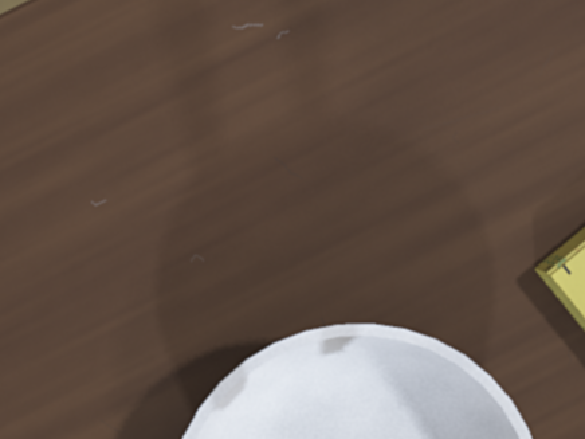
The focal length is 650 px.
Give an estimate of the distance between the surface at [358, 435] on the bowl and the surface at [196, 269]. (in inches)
Approximately 2.7 in.

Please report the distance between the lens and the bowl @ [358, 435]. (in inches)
Approximately 7.6 in.

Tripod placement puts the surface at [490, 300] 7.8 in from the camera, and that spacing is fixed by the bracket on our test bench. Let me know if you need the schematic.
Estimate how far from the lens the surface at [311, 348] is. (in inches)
Approximately 6.9 in.

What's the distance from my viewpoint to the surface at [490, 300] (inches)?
7.8 in.

